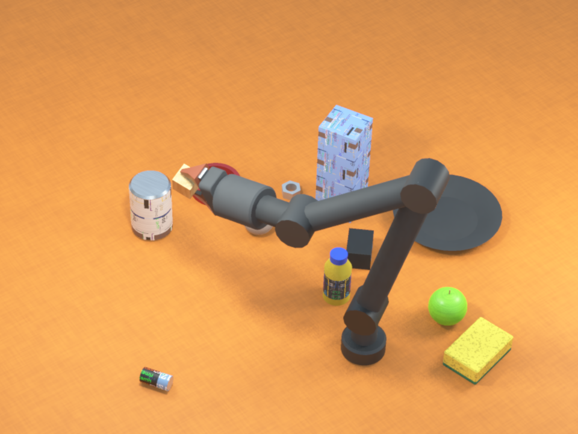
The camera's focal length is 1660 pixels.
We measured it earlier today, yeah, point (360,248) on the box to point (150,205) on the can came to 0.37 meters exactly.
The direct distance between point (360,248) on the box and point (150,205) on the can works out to 0.37 meters.
